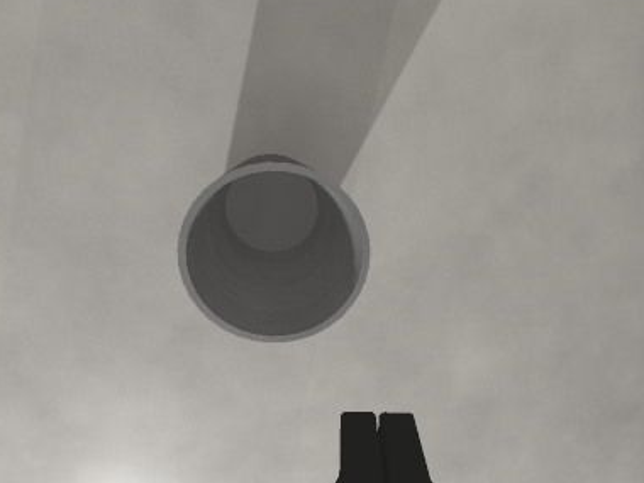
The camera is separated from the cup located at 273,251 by 30 cm.
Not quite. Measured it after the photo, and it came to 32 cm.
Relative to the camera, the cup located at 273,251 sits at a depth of 32 cm.
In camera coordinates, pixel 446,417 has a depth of 37 cm.
